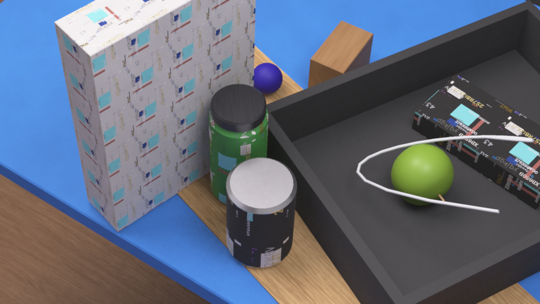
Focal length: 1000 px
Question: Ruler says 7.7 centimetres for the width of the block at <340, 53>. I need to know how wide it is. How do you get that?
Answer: Real size ≈ 7.7 cm (your figure)
There's nothing to calculate: the width is 7.7 cm.
